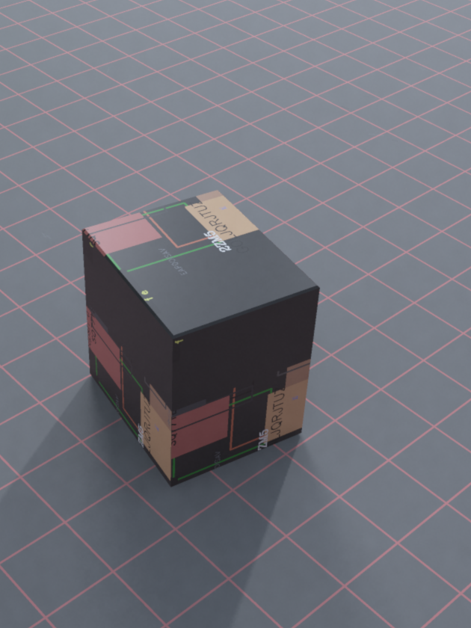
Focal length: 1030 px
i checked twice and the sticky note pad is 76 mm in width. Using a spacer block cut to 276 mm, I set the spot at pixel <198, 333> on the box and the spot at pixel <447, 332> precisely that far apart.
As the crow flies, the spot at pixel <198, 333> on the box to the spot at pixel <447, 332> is 276 mm.
